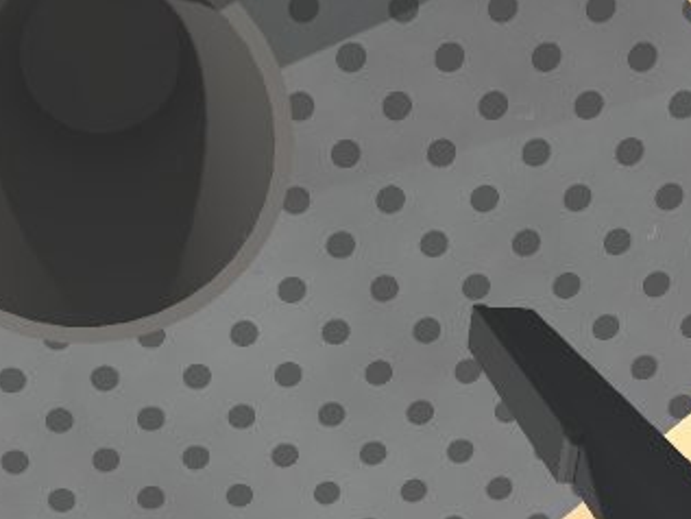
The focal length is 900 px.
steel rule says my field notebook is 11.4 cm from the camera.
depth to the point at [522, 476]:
30 cm
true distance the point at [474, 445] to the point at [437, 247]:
6.6 cm
